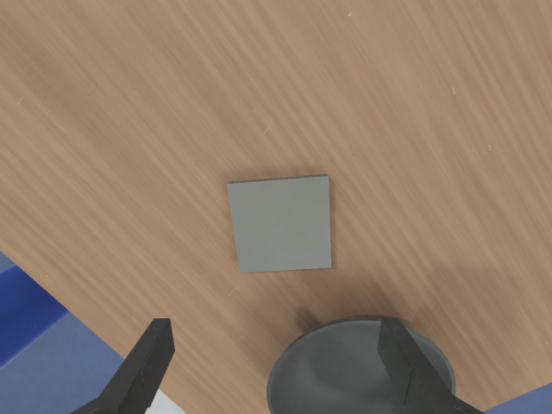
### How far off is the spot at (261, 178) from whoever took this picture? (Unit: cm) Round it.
Roughly 20 cm

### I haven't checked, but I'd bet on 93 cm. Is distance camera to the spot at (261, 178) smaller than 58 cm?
Yes

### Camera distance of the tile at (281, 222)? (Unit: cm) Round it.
Roughly 20 cm

